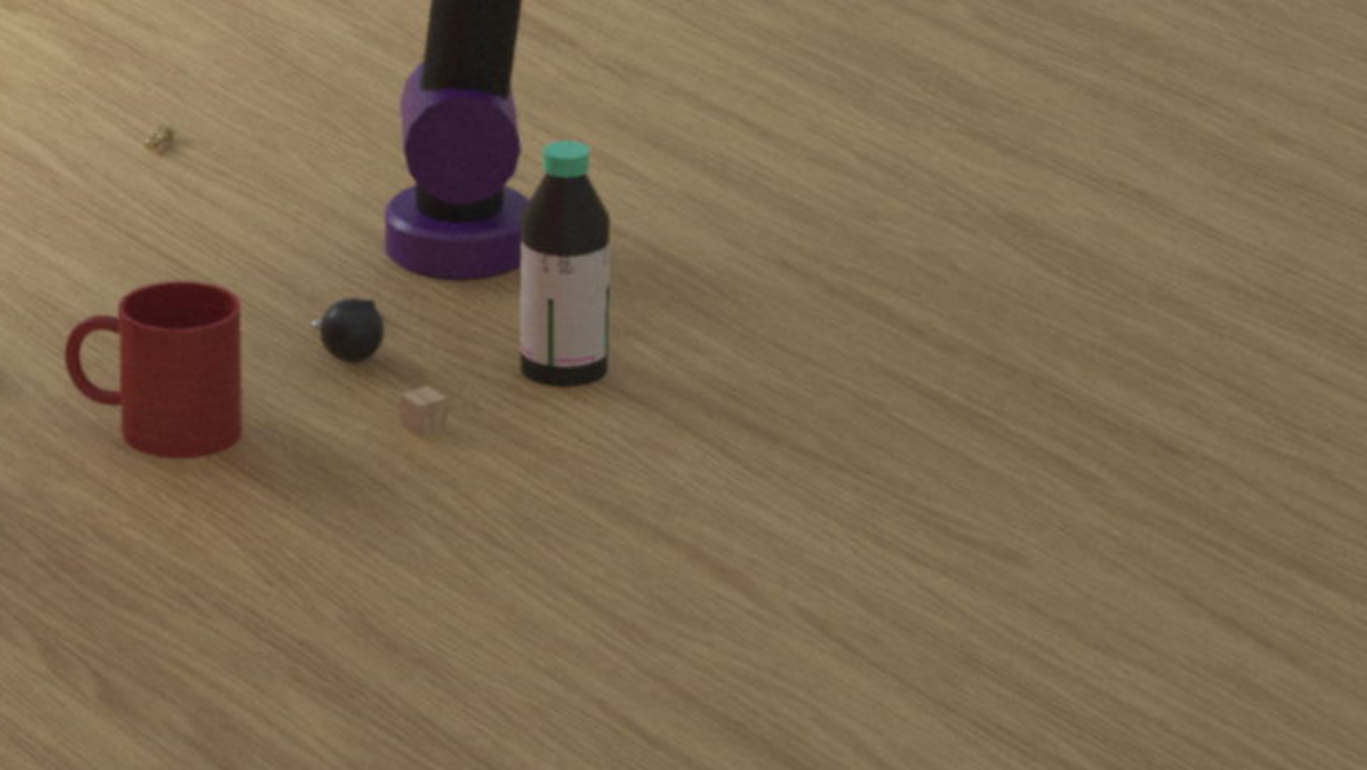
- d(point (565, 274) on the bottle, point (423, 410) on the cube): 0.13 metres
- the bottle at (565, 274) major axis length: 0.16 metres
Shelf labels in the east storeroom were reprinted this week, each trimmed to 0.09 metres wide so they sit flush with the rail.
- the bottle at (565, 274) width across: 0.06 metres
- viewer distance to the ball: 3.6 metres
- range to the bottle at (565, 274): 3.56 metres
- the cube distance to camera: 3.52 metres
